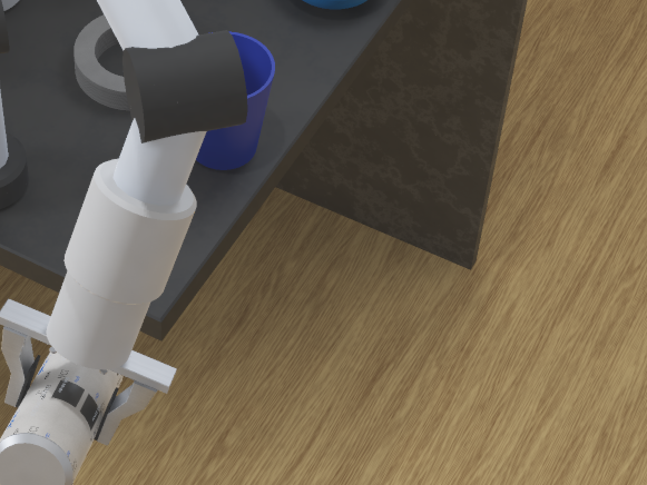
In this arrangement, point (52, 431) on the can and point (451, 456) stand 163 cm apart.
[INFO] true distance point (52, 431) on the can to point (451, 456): 163 cm.
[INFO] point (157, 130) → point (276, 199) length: 200 cm.
